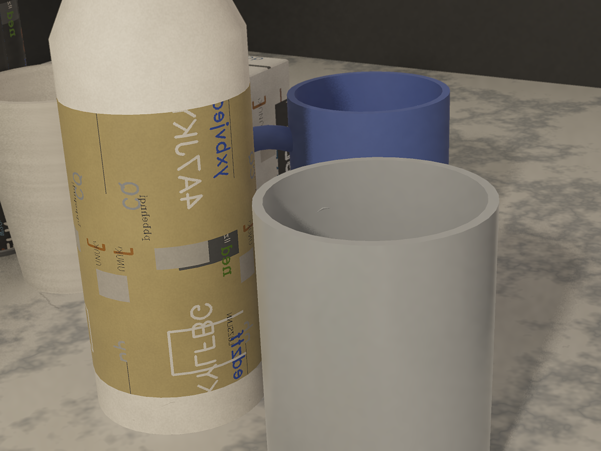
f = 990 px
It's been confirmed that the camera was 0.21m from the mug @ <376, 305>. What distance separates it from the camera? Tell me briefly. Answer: Depth: 0.21m.
